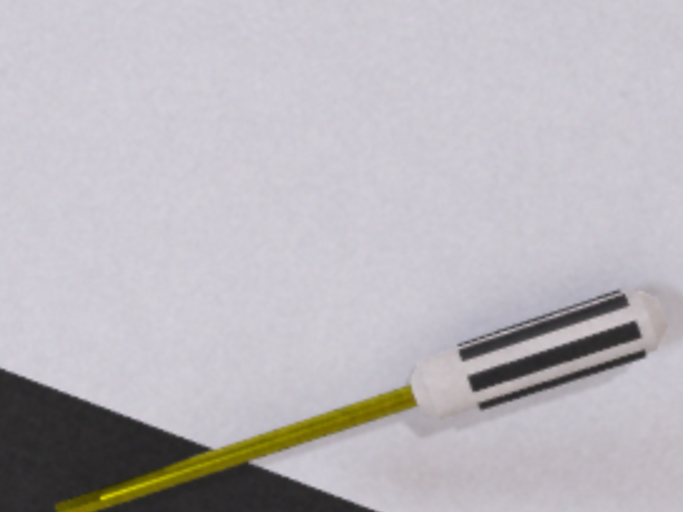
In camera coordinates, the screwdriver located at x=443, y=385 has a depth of 19.8 cm.
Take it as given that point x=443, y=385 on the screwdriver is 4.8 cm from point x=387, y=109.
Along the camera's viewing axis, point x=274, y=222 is 18.7 cm out.
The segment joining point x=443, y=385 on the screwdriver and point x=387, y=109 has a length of 4.8 cm.
